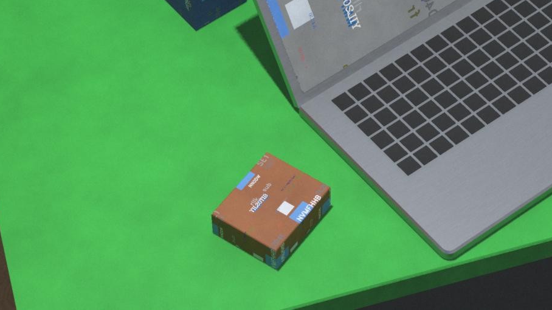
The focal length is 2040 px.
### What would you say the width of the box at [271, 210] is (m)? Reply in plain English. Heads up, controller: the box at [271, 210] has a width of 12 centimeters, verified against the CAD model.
The answer is 0.12 m.

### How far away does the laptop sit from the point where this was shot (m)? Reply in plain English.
Depth: 2.63 m.

